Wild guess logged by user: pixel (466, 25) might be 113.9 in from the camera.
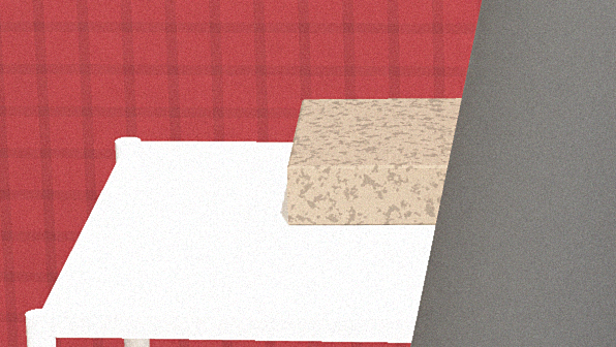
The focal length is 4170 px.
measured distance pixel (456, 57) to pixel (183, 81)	8.7 in
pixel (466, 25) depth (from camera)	130.6 in
